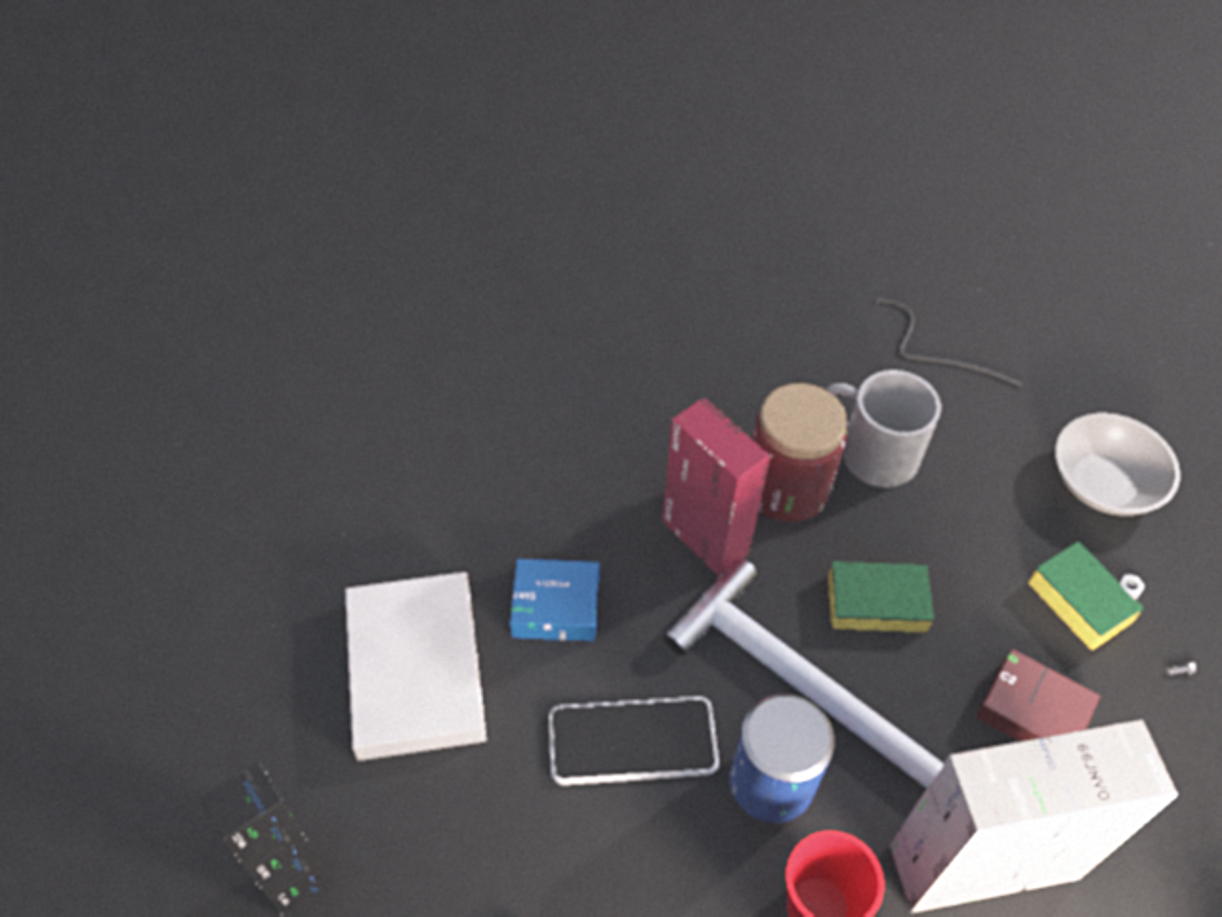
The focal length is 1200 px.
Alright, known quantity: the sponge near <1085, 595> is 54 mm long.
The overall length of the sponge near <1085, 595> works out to 54 mm.
